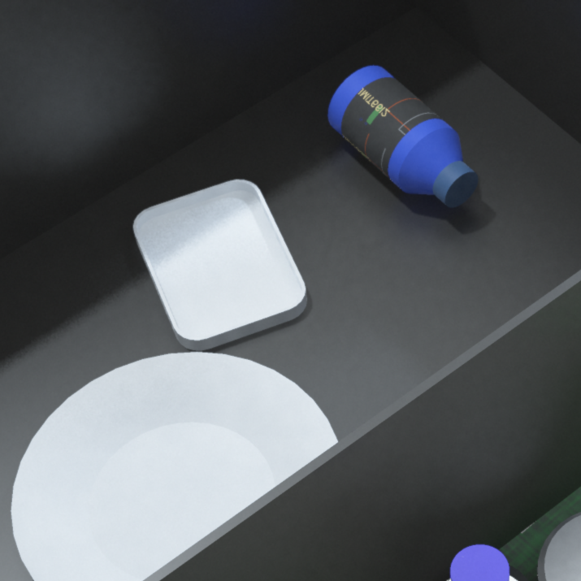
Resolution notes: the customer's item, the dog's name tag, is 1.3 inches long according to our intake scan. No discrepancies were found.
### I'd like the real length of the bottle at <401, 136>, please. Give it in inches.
approx. 4.8 inches

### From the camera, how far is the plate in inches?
approx. 46.2 inches

